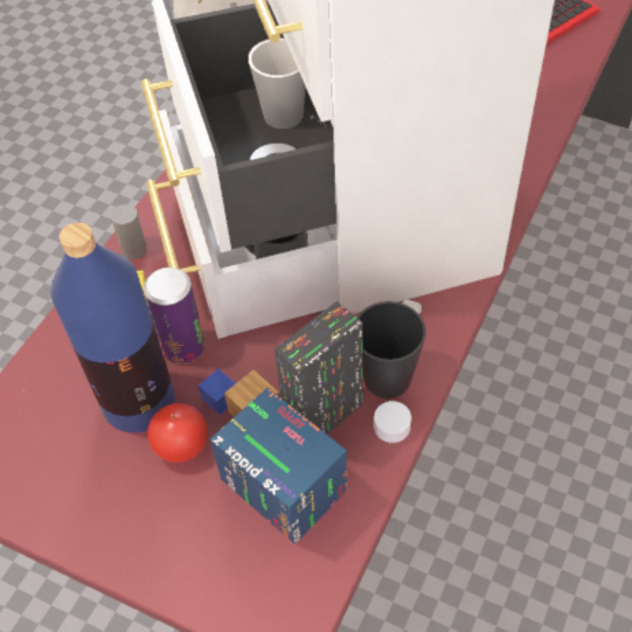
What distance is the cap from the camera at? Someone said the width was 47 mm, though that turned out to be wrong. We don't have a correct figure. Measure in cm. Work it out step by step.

Actual size ≈ 4.0 cm
Opposite edges: (375, 422), (409, 422)
Apparent size = 409 − 375 = 34 px
Focal length ≈ 950 px
Depth = focal length × actual size / apparent size = 950 × 4.0 / 34 = 111.8 cm
